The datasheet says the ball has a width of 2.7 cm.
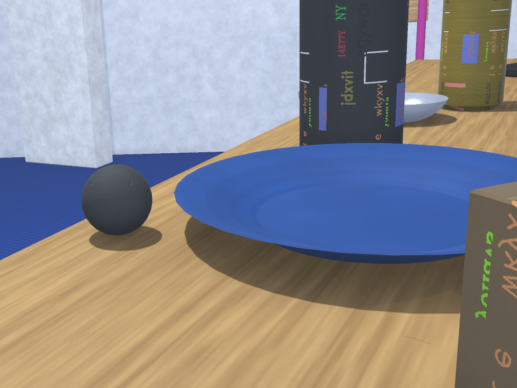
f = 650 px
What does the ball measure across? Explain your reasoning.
Actual span ≈ 2.7 cm, as given
So the width is 2.7 cm.
